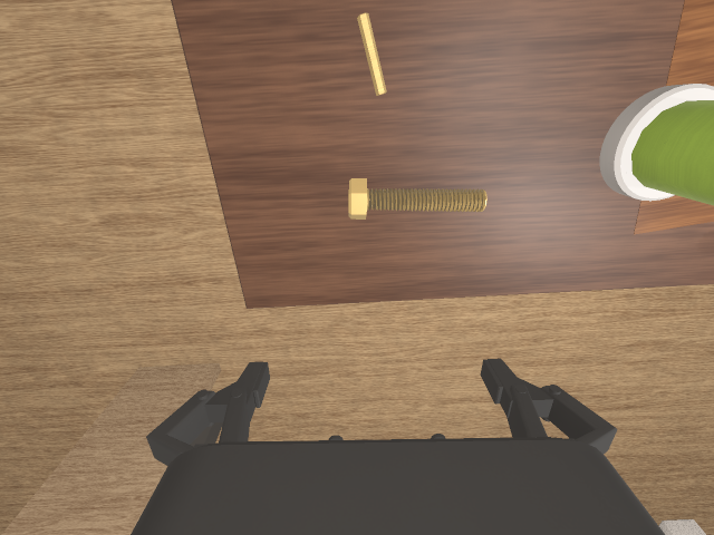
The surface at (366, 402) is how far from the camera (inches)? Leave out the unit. 56.2
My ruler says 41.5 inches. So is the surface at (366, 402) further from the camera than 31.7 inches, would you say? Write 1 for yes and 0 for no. 1
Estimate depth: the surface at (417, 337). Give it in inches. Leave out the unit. 36.9
